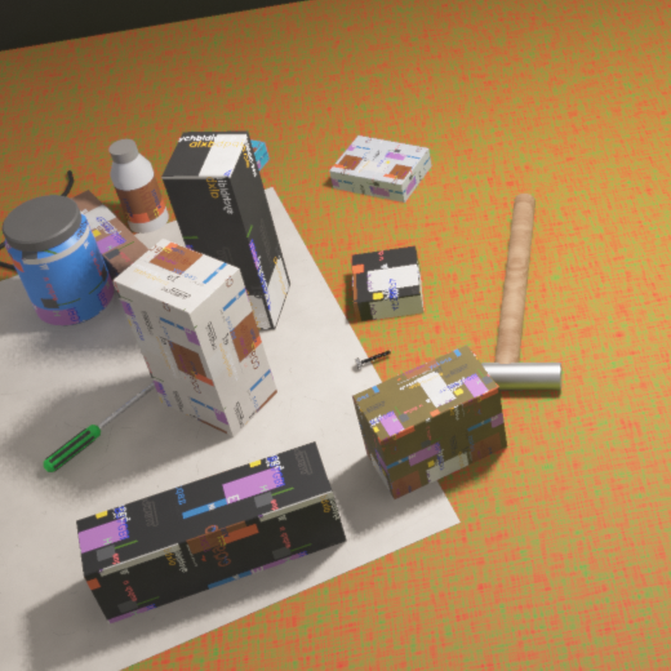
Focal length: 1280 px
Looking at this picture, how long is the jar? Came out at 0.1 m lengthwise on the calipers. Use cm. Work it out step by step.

True span ≈ 10.0 cm (your figure)
No estimate is needed, so the answer is 10.0 cm.
